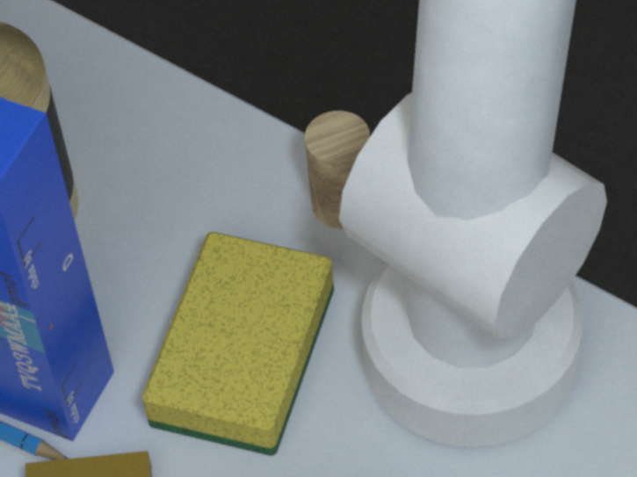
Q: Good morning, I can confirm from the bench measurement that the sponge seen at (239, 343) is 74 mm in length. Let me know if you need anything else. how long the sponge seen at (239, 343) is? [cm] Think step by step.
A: Real size ≈ 7.4 cm (from the question)
So the length is 7.4 cm.
